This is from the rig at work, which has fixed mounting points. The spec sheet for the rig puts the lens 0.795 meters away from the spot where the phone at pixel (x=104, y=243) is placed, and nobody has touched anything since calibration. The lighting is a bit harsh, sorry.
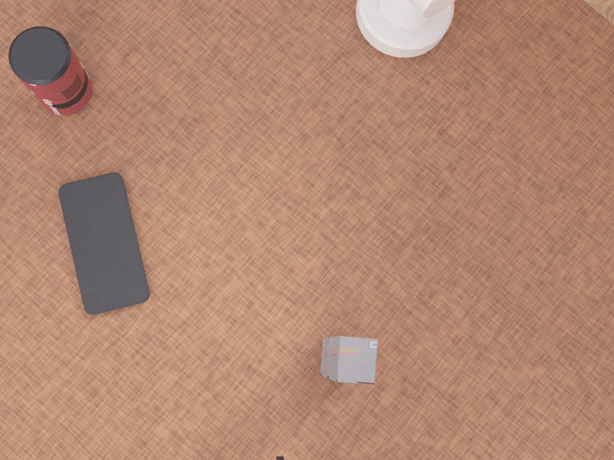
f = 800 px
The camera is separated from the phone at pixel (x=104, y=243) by 0.795 meters.
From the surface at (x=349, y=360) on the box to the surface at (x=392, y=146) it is 0.281 meters.
